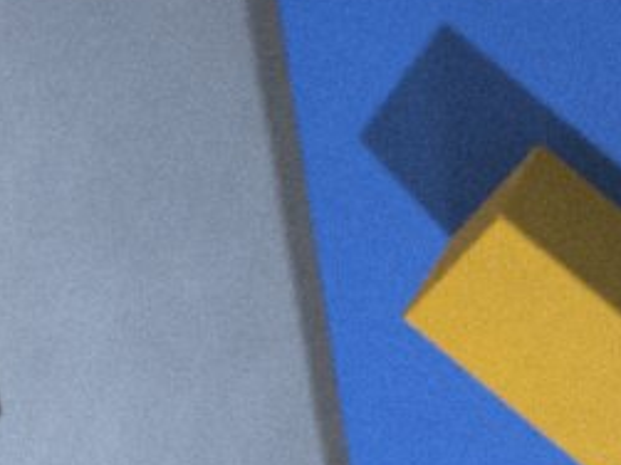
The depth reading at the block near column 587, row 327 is 0.25m.
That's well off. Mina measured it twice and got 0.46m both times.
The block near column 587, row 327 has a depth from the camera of 0.46m.
